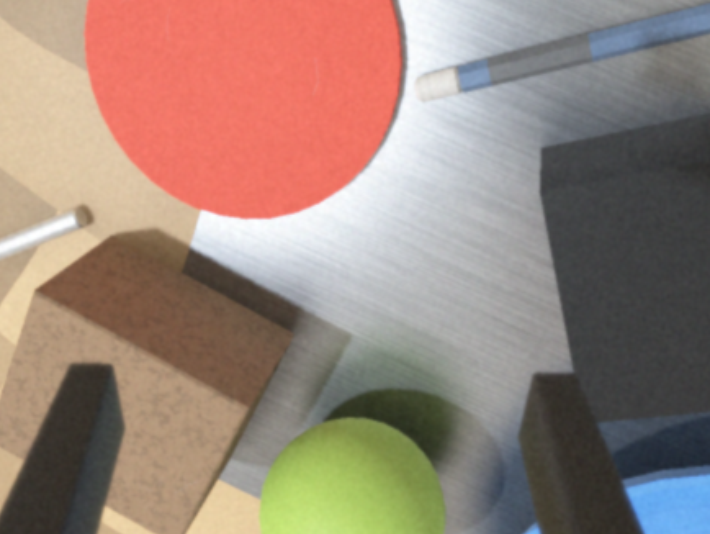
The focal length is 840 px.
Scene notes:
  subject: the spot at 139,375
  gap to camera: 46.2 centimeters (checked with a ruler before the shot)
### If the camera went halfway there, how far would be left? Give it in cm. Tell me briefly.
That comes to 23.1 centimeters.

